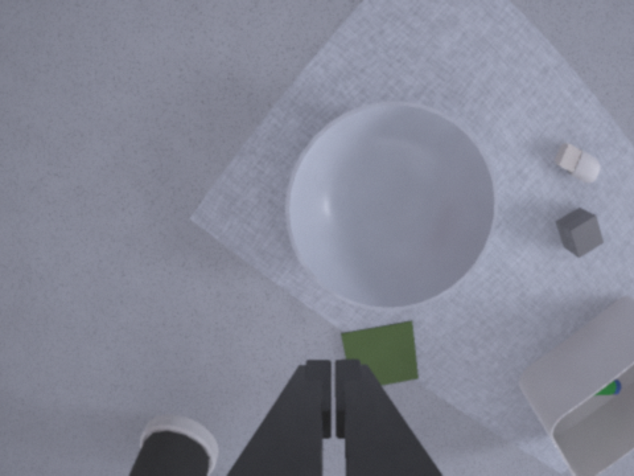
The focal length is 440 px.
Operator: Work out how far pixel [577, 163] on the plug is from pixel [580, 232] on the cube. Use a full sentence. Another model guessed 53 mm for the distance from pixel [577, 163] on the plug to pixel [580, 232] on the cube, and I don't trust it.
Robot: In the real scene, pixel [577, 163] on the plug and pixel [580, 232] on the cube are separated by 61 mm, point to point.
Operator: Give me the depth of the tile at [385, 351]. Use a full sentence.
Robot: The distance from the camera to the tile at [385, 351] is 403 mm.
